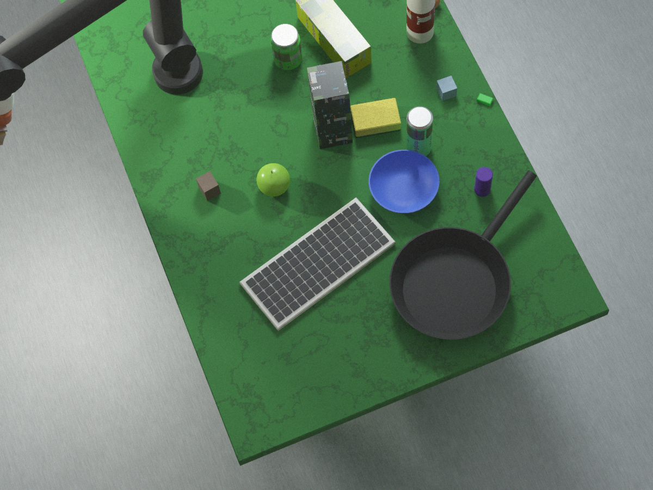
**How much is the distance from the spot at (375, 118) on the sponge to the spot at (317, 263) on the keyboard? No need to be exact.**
Roughly 34 centimetres

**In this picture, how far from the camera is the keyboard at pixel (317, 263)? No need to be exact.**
Roughly 263 centimetres

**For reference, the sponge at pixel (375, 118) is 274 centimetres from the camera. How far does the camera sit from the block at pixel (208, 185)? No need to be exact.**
Roughly 269 centimetres

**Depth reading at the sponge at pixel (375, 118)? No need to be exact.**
274 centimetres

